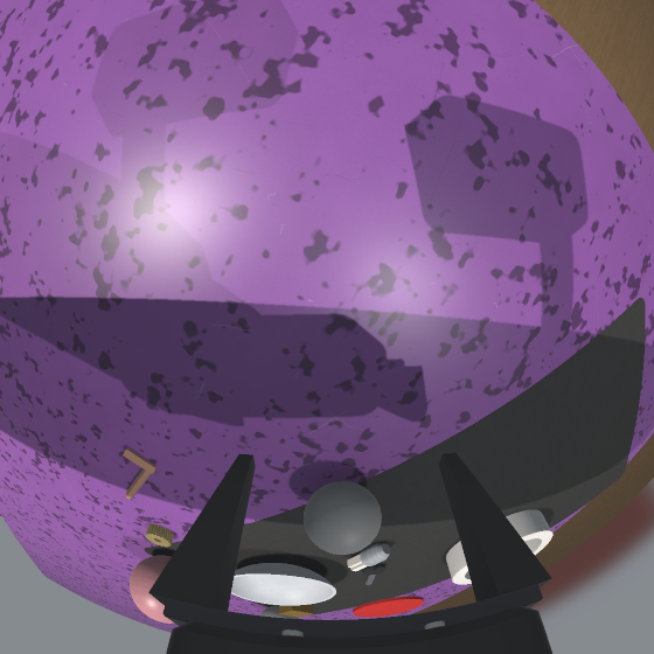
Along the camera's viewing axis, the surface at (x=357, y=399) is 133 millimetres out.
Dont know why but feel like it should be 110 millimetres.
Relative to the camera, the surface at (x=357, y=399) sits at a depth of 133 millimetres.
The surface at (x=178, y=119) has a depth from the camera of 83 millimetres.
